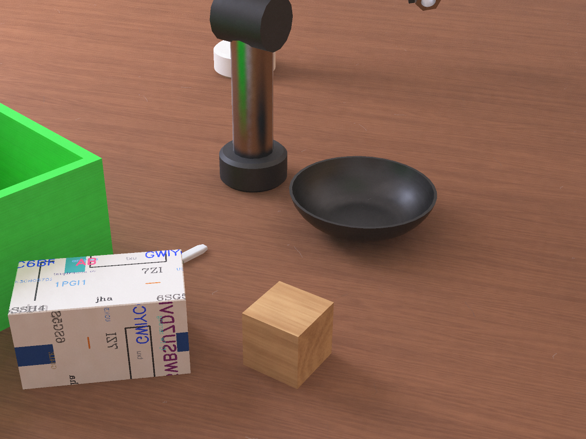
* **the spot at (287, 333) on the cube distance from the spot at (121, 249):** 25.3 centimeters
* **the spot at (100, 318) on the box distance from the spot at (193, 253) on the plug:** 18.9 centimeters
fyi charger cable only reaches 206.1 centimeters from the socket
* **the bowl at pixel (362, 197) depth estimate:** 90.3 centimeters
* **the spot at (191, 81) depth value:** 118.8 centimeters
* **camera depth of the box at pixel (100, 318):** 63 centimeters
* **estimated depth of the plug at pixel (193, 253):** 80.8 centimeters
